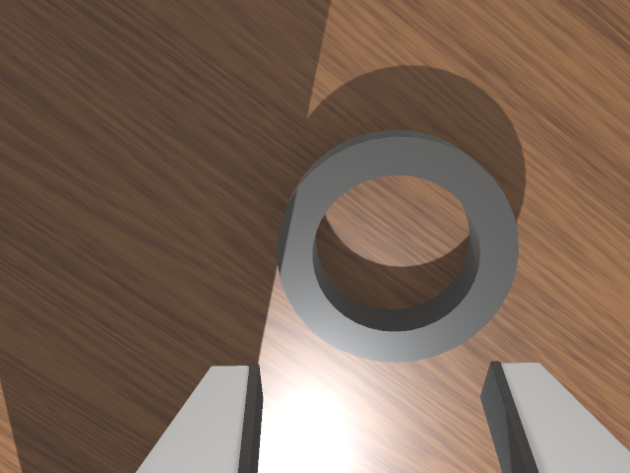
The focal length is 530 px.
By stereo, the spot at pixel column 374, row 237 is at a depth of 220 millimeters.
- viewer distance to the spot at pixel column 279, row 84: 204 millimeters
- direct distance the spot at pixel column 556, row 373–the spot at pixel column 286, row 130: 156 millimeters
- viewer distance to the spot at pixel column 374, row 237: 220 millimeters
